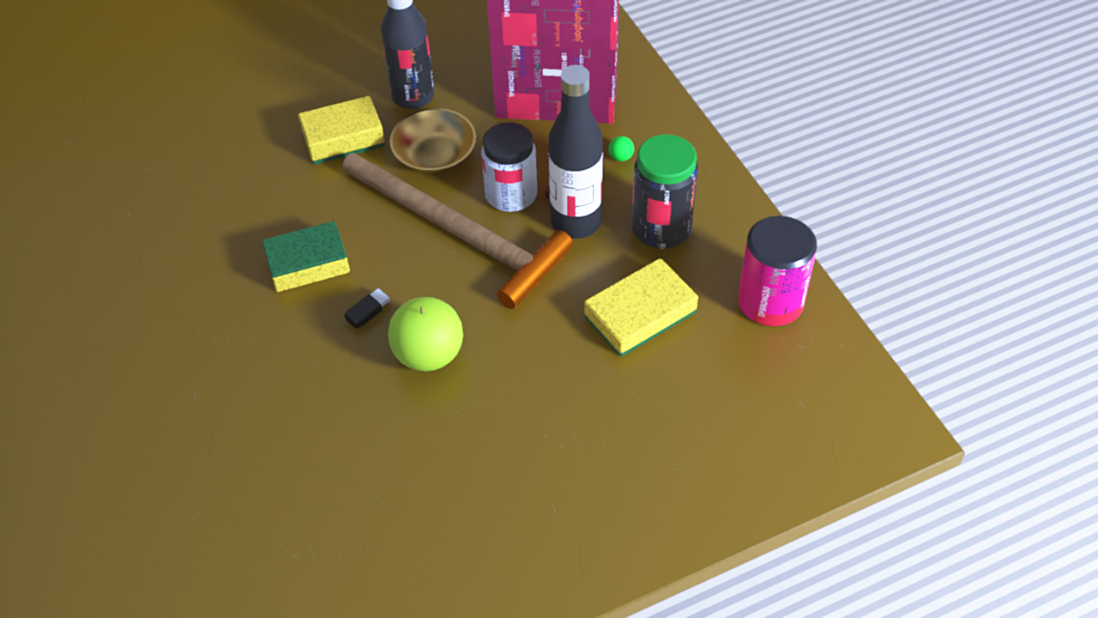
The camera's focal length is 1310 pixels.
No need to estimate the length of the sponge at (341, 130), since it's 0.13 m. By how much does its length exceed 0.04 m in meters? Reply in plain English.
It works out to 0.09 m.

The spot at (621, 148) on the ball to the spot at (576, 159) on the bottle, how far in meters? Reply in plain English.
In the real scene, the spot at (621, 148) on the ball and the spot at (576, 159) on the bottle are separated by 0.24 m, point to point.

